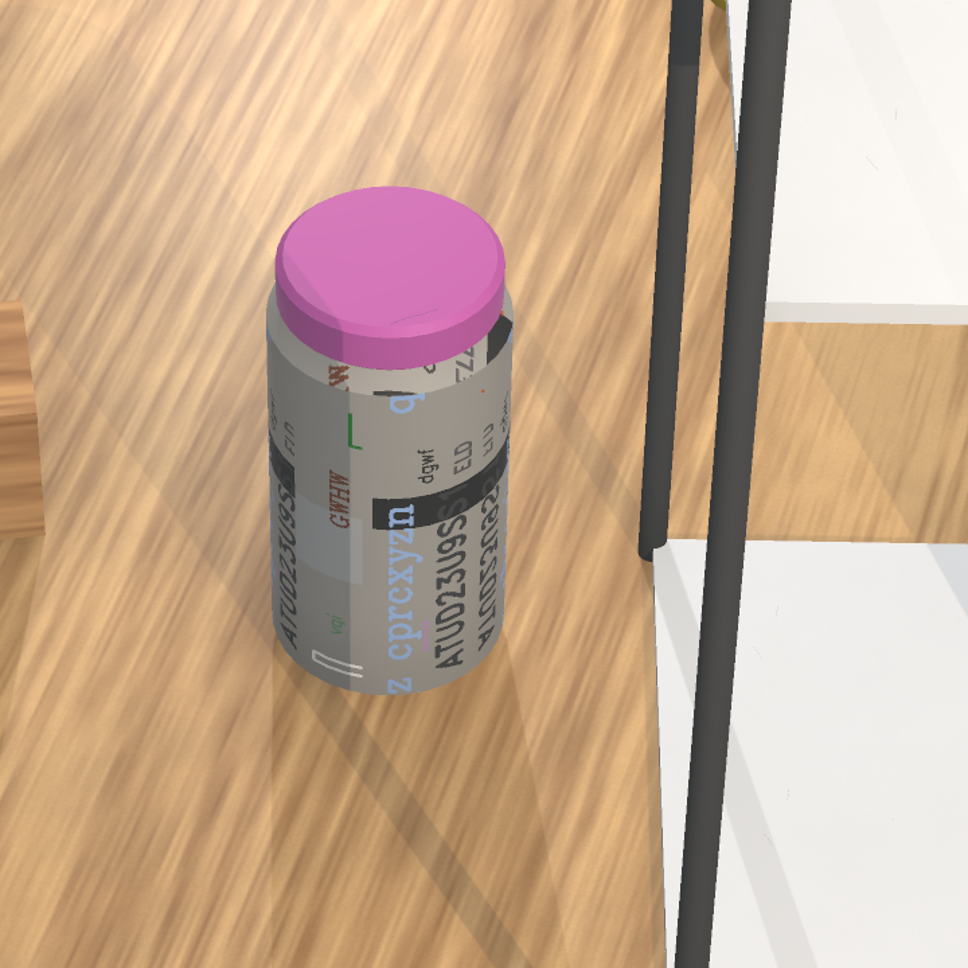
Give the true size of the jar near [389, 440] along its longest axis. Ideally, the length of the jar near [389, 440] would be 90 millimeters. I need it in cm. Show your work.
Depth ≈ 119.6 cm
Endpoints: (389, 186), (389, 694)
Apparent size = 694 - 186 = 508 px
Focal length ≈ 4390 px
Actual size = depth × apparent size / focal length = 119.6 × 508 / 4390 = 13.8 cm
